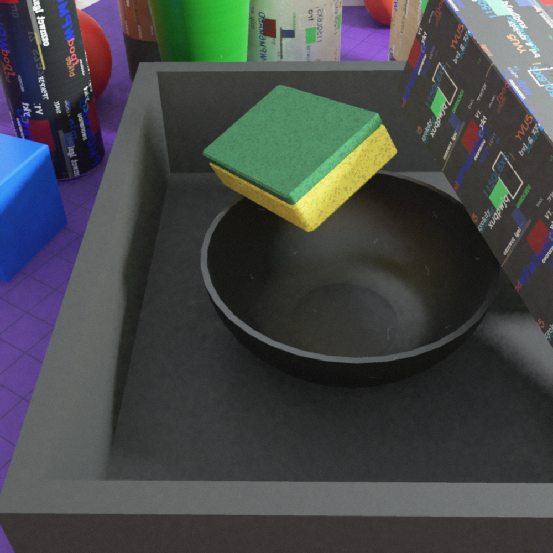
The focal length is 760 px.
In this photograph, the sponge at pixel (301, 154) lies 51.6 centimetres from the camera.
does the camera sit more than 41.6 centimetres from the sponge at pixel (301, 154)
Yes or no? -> Yes.
